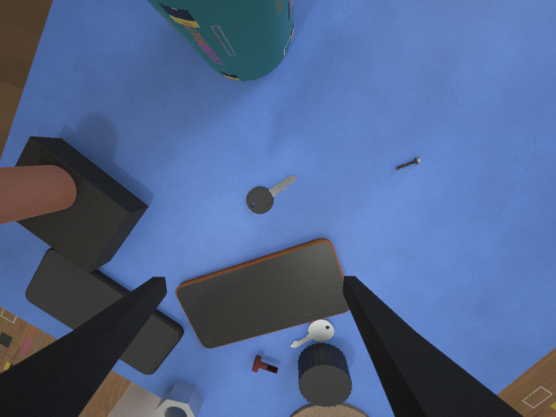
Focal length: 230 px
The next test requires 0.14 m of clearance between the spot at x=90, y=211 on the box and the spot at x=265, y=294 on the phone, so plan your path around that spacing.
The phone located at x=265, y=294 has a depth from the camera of 0.21 m.
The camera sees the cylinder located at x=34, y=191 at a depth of 0.15 m.
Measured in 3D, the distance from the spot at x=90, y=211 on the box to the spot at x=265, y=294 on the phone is 0.16 m.
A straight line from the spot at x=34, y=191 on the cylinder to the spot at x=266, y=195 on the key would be 0.16 m long.
